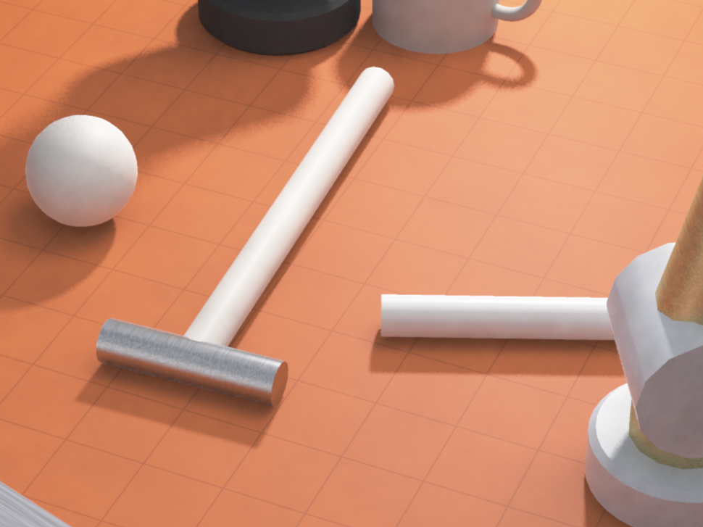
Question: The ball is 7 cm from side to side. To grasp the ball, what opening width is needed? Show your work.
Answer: Actual size = 7.0 cm (from the question)
There's nothing to calculate: the width is 7.0 cm.
